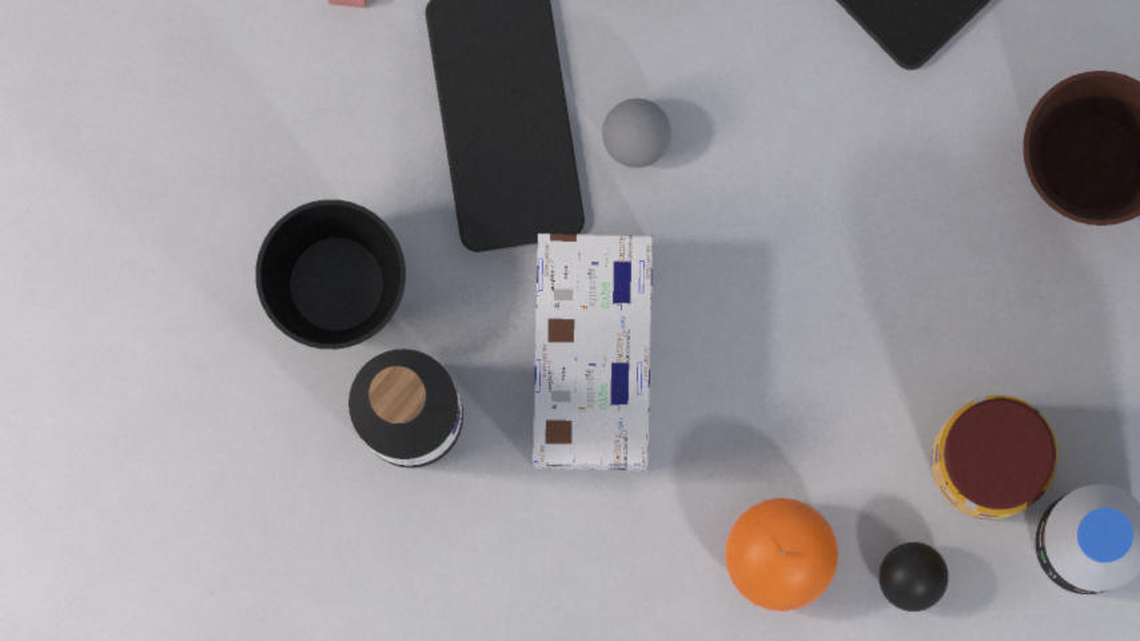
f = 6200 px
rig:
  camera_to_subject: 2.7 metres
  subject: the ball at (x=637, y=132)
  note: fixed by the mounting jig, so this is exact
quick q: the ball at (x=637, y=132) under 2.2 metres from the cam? No.
